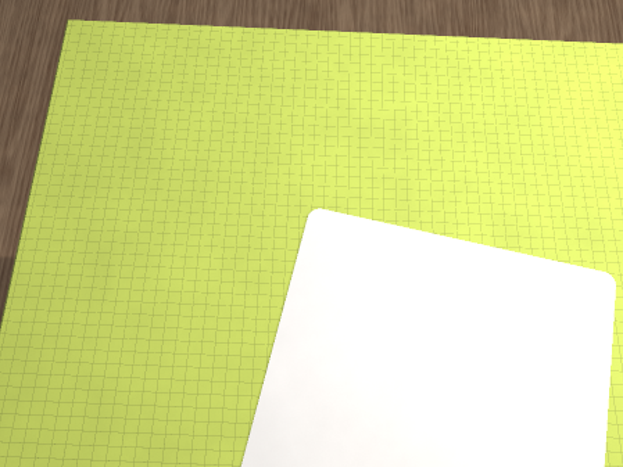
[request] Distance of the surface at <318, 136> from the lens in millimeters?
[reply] 549 mm from the camera.
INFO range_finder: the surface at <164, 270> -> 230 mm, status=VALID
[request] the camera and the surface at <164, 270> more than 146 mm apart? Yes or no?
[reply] yes
